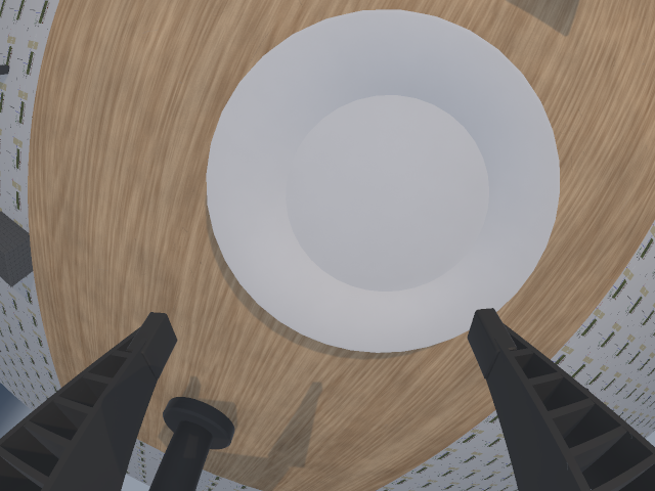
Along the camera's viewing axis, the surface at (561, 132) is 16.1 centimetres out.
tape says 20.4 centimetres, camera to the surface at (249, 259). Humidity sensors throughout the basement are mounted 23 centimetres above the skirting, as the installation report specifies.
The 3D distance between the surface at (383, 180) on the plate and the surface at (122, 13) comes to 22 centimetres.
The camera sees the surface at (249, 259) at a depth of 20.4 centimetres.
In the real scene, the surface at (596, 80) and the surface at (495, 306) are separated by 18.1 centimetres, point to point.
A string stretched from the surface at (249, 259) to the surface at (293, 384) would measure 14.1 centimetres.
